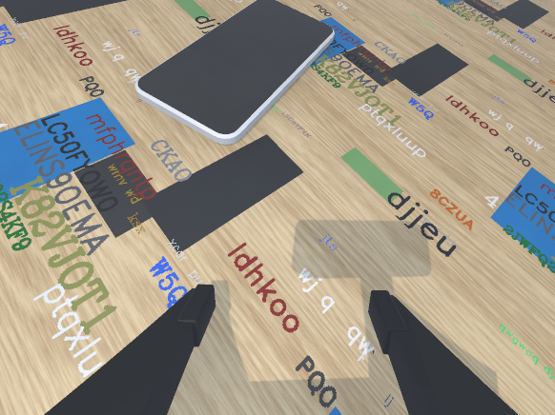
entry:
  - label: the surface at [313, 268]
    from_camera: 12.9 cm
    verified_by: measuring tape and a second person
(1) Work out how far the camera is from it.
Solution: 12.9 cm
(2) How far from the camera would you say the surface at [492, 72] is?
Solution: 22.8 cm
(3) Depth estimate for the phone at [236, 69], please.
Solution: 17.7 cm
